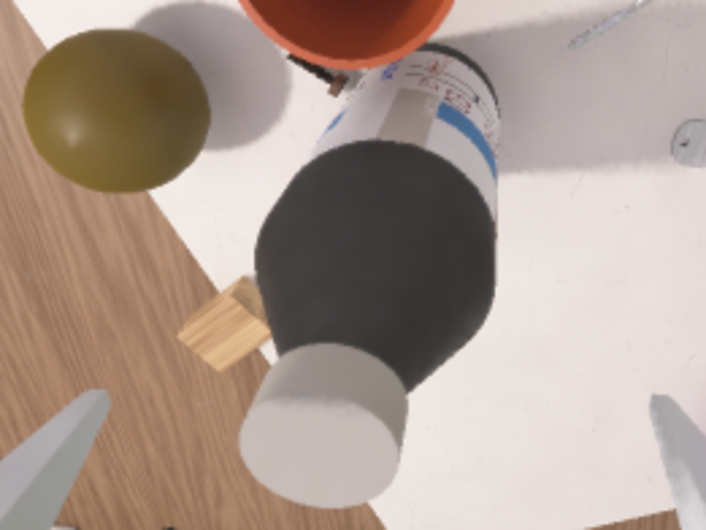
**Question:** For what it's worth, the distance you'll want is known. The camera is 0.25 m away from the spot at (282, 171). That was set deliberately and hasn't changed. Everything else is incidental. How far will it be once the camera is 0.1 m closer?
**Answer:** Going by the figure you gave, it's 0.15 m.

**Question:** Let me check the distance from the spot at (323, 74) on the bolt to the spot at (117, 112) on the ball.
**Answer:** I get 0.065 m.

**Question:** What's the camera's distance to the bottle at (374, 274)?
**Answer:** The camera is 0.113 m from the bottle at (374, 274).

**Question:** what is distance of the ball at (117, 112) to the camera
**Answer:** Depth: 0.194 m.

